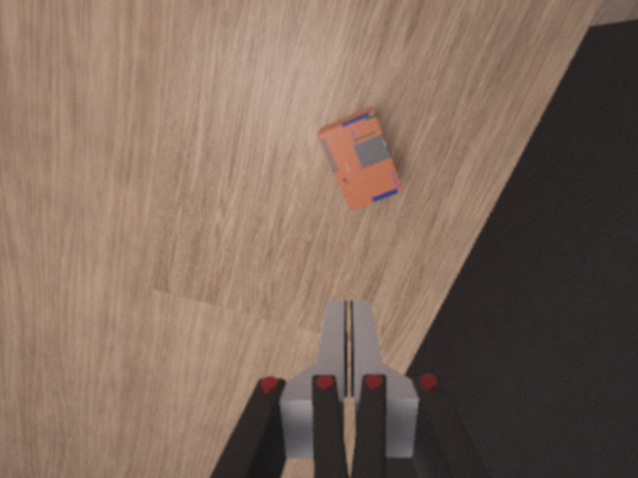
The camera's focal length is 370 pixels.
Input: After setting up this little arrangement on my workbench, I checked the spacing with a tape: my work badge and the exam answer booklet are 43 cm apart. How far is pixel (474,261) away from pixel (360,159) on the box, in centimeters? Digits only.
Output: 92.4
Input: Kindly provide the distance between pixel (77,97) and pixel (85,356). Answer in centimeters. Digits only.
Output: 36.5
